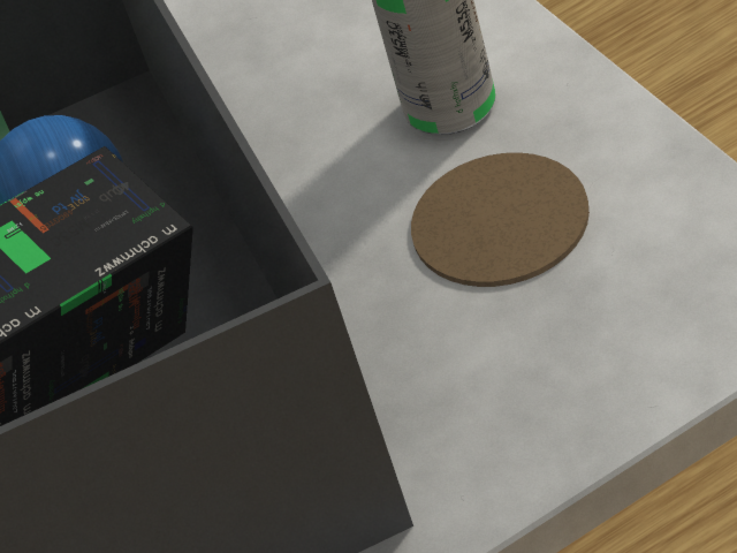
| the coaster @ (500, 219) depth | 1.12 m. |
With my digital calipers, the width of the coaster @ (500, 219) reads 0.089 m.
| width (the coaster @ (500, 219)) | 0.089 m. |
